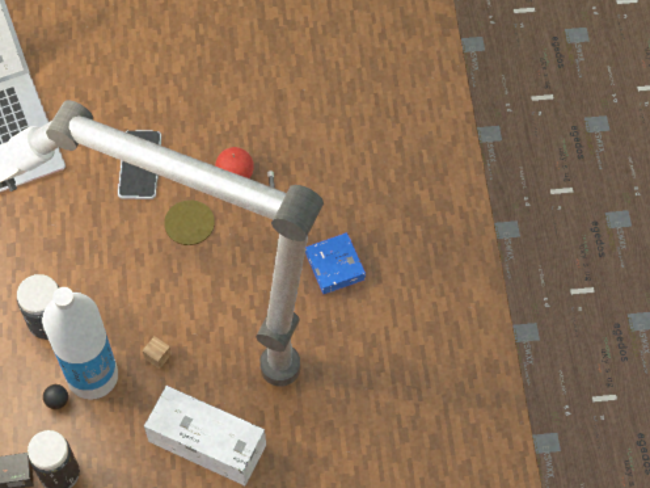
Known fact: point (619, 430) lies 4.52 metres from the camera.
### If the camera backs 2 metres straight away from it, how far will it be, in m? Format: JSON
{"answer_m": 6.52}

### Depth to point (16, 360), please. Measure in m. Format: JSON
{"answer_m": 3.33}

